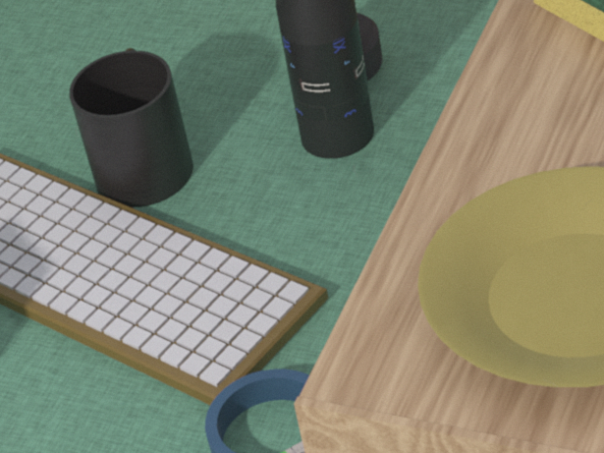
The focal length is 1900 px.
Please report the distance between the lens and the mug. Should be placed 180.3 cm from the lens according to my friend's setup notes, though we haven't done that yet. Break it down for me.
Actual size ~ 8.1 cm
Edges: (82, 143), (180, 115)
Size in pixels = sqrt((180 - 82)**2 + (143 - 115)**2) = 102 px
Depth = focal length * actual size / size in pixels = 1900 * 8.1 / 102 = 150.9 cm
